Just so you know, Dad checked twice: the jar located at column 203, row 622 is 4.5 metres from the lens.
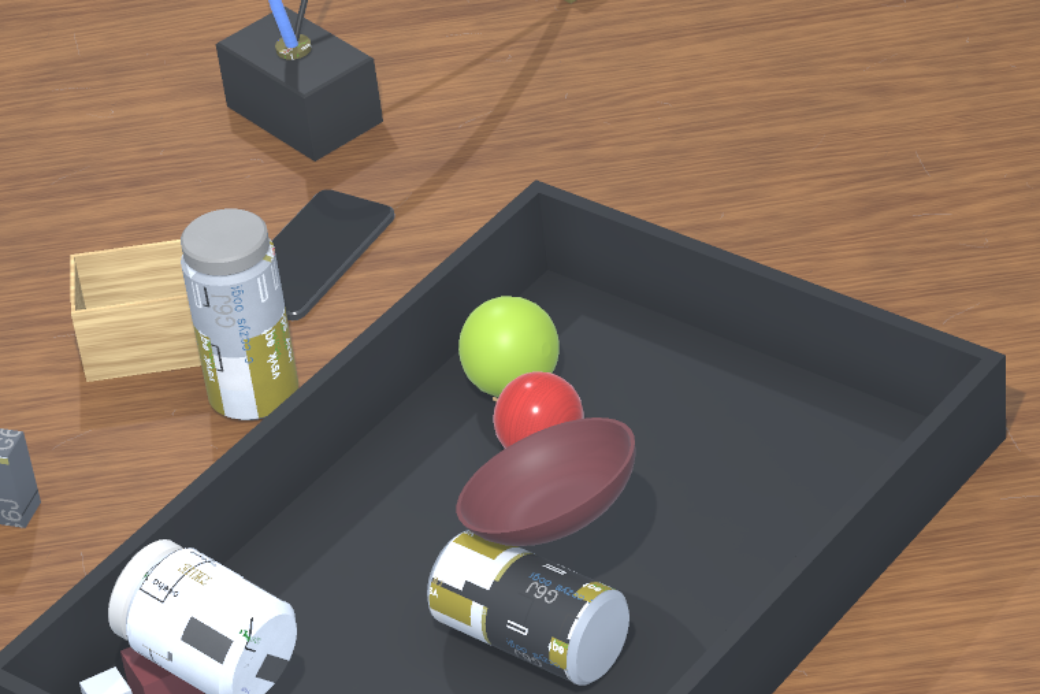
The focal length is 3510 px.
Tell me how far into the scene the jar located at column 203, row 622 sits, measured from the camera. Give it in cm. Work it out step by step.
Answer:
Distance = 450.0 cm (as stated)
There's nothing to calculate: the depth is 450.0 cm.
